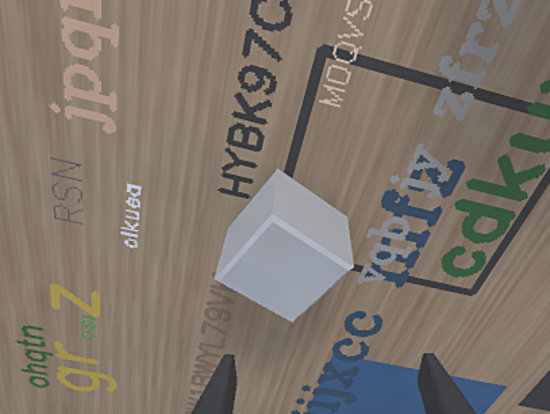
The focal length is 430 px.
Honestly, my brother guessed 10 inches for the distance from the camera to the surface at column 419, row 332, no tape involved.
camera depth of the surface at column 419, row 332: 7.6 inches
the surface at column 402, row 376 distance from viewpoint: 8.3 inches
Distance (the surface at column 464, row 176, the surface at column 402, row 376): 4.4 inches
